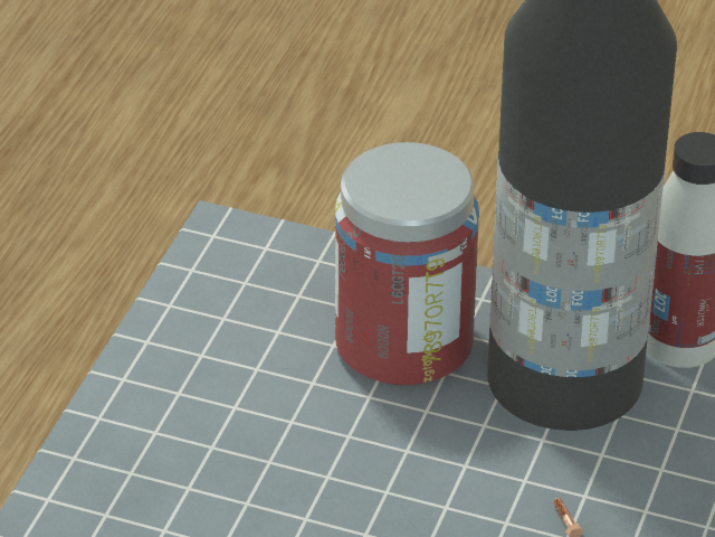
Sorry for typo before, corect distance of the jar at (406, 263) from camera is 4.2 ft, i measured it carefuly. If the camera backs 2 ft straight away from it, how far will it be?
6.2 ft.
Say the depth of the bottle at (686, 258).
4.3 ft.
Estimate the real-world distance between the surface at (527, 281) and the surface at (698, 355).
0.4 ft.
